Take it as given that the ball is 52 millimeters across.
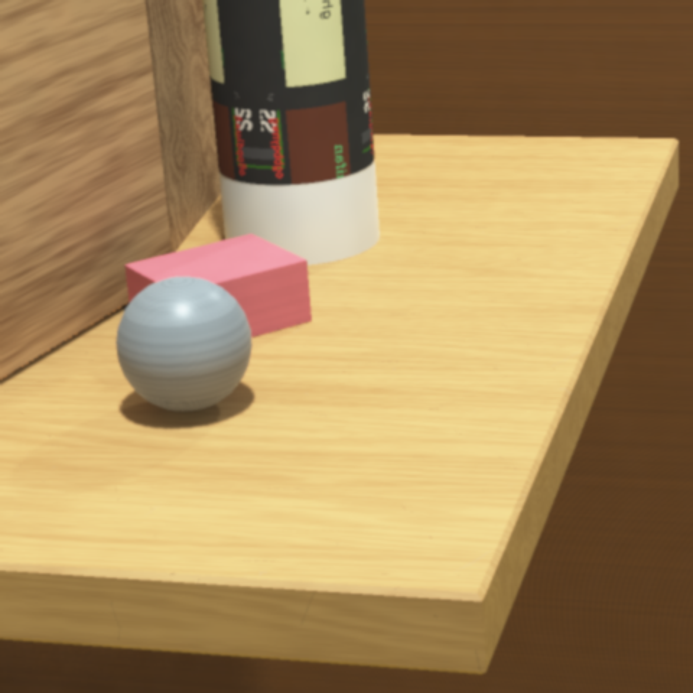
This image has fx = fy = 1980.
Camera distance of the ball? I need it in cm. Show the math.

True size ≈ 5.2 cm (from the question)
Edge pixels: (119, 365), (247, 322)
Size in the image = sqrt((247 - 119)^2 + (365 - 322)^2) = 135 px
Distance from the camera = focal length * true size / size in the image = 1980 * 5.2 / 135 = 76.3 cm
